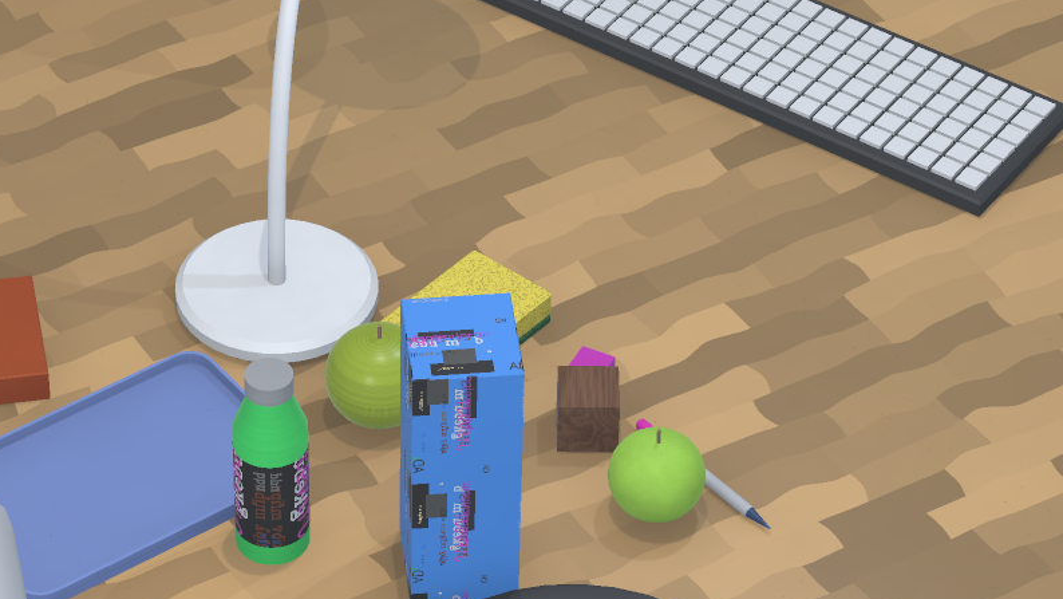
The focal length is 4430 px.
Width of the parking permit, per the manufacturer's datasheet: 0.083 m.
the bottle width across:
0.05 m
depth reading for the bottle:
2.71 m
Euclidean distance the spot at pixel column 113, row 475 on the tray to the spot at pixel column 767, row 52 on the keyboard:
0.61 m
